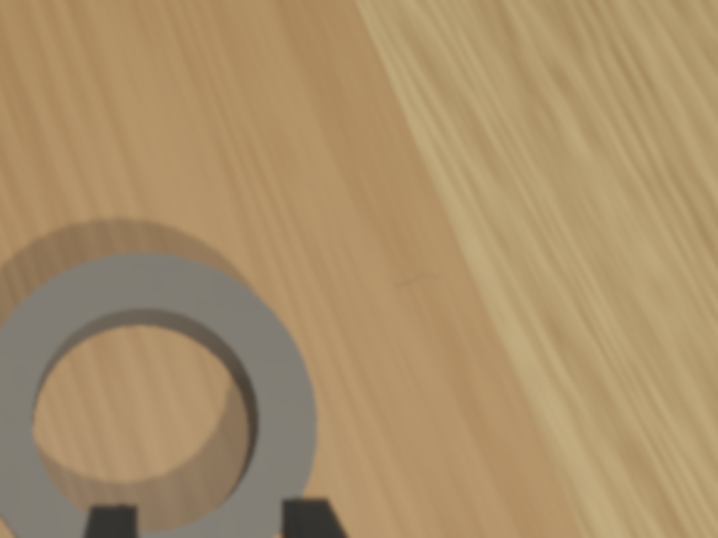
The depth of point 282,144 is 47cm.
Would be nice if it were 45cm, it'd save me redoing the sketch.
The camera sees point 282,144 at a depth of 47cm.
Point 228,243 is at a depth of 45cm.
